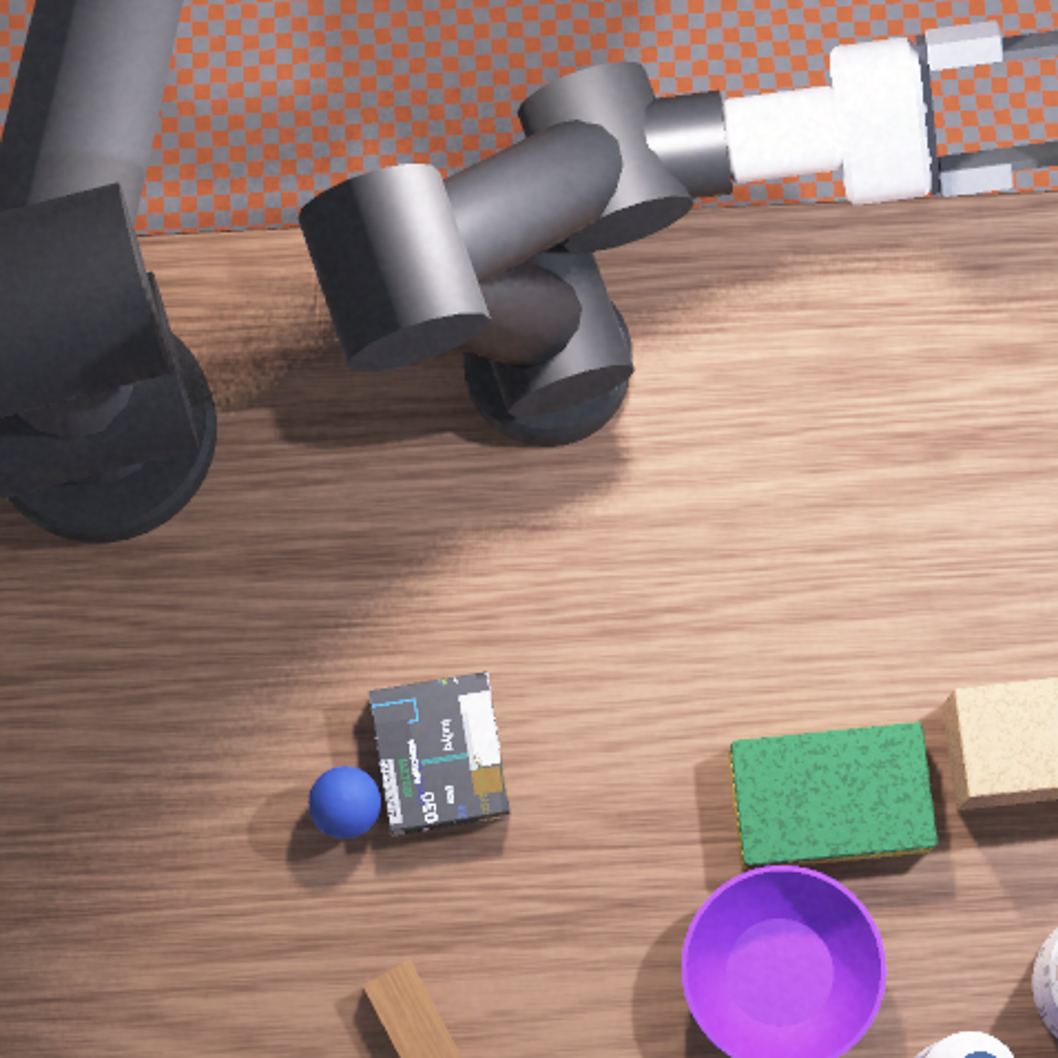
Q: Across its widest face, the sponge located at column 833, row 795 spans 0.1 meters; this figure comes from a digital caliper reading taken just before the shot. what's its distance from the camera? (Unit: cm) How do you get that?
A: Real size = 10.0 cm (your figure)
Opposite edges: (826, 731), (839, 858)
Size in pixels = √((839 − 826)² + (858 − 731)²) = 128 px
Focal length ≈ 3490 px
Depth = focal length × real size ÷ size in pixels = 3490 × 10.0 ÷ 128 = 272.7 cm
